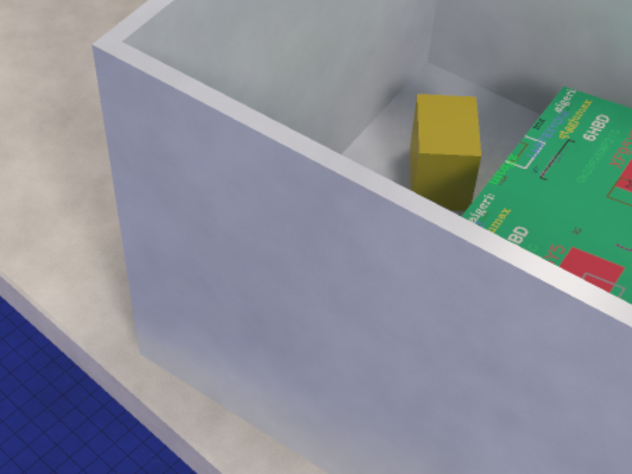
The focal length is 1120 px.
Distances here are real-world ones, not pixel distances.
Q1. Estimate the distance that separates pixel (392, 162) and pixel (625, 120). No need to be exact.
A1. 0.15 metres

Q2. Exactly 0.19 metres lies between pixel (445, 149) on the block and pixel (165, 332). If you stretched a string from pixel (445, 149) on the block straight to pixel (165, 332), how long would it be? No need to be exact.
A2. 0.19 metres

